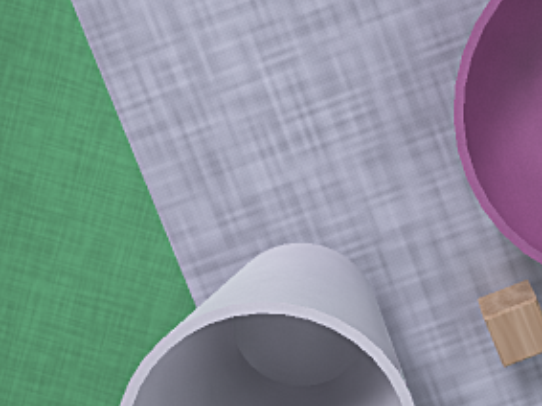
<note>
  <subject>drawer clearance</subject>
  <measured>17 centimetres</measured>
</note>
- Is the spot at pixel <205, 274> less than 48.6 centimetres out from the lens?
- Yep
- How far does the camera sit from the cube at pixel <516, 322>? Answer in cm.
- 27.4 centimetres
